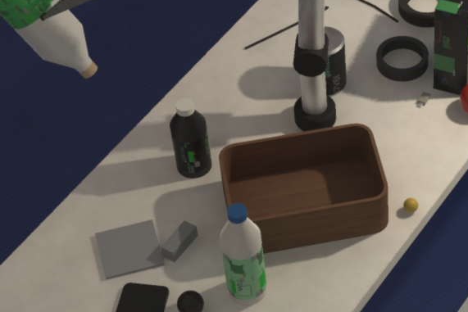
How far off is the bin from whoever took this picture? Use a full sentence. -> In camera coordinates, the bin has a depth of 2.6 metres.
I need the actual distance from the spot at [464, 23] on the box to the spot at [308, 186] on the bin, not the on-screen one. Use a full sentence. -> The spot at [464, 23] on the box and the spot at [308, 186] on the bin are 0.4 metres apart.
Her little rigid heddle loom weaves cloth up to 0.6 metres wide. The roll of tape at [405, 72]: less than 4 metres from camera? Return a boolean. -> true
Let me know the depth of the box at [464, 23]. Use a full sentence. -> The z-distance from the camera to the box at [464, 23] is 2.6 metres.
